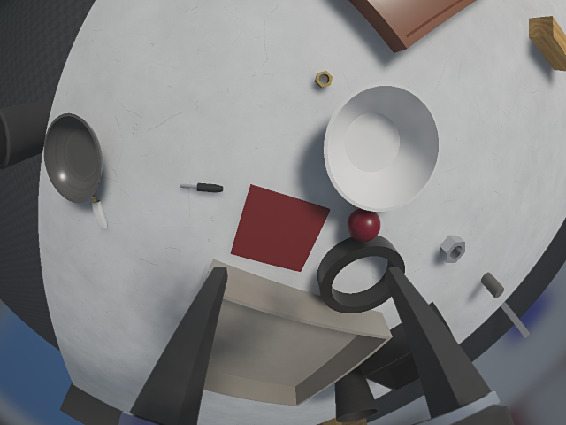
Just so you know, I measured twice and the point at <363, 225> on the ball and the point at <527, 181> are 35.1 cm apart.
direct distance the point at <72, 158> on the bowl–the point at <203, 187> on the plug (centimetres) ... 19.4
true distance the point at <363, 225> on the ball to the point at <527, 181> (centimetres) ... 35.1
